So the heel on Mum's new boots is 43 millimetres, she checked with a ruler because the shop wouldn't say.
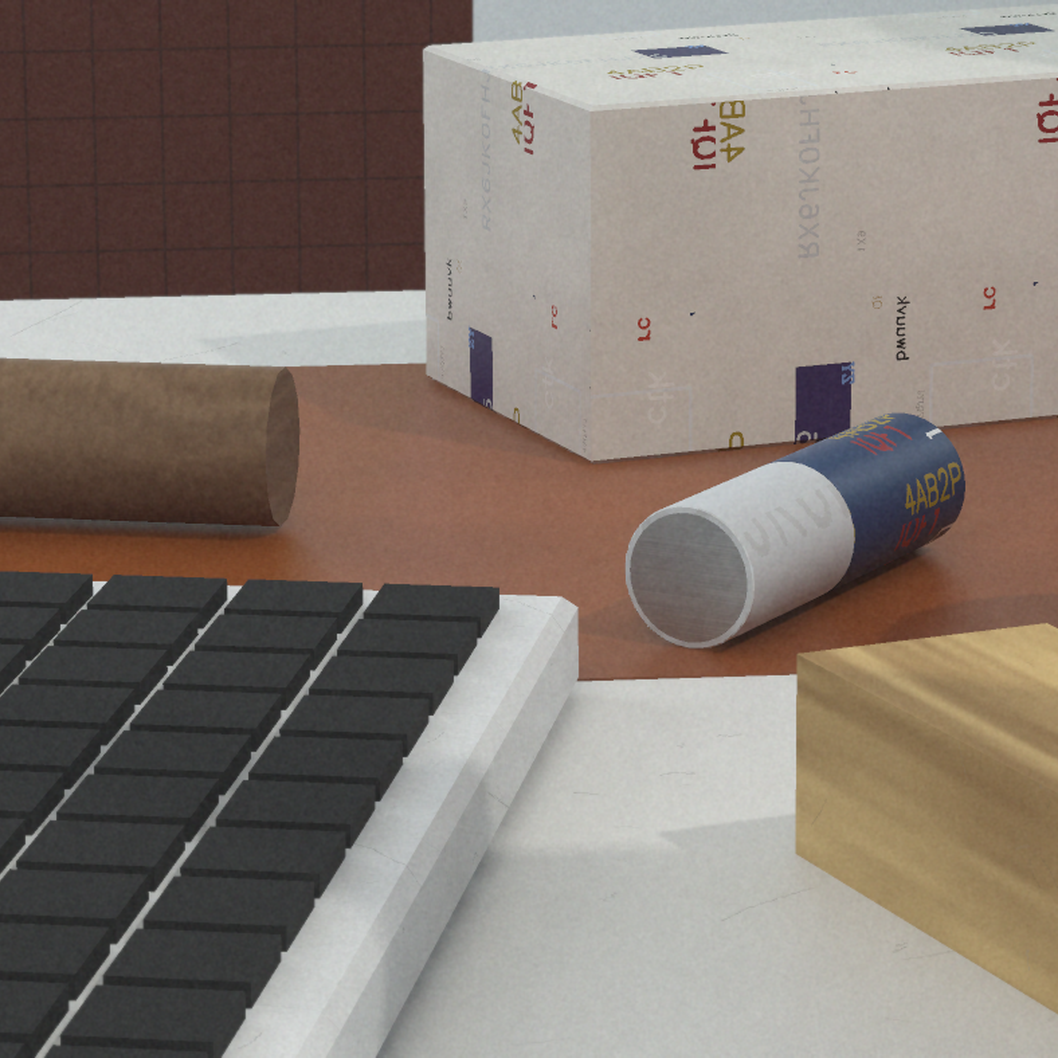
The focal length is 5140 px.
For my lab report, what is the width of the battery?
20 millimetres.
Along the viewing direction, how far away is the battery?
737 millimetres.
